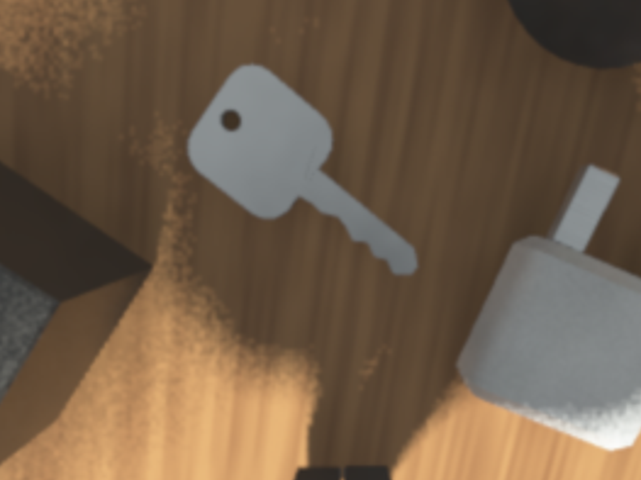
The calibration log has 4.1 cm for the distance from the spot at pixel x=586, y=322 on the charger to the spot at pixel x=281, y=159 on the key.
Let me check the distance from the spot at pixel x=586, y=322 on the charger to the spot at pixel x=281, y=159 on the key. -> 4.1 cm
